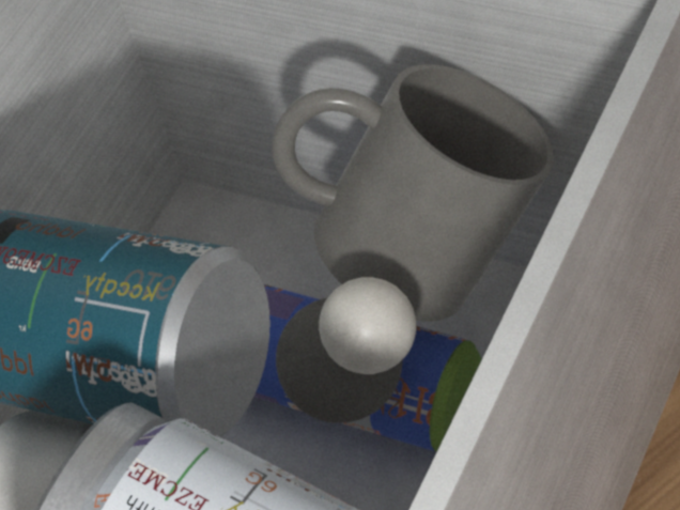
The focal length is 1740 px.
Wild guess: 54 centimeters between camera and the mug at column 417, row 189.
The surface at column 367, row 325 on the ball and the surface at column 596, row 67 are 15 centimeters apart.
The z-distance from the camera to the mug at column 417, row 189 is 72.1 centimeters.
